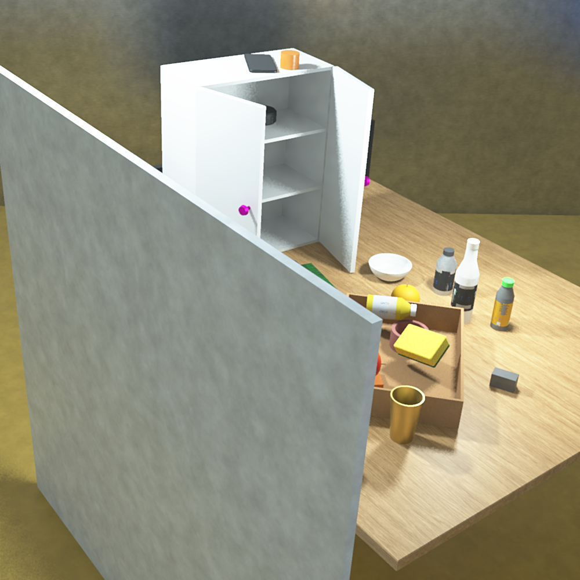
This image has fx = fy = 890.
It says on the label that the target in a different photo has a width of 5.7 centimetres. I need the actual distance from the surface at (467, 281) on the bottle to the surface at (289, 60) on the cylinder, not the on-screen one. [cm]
75
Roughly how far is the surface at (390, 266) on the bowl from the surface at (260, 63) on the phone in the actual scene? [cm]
68
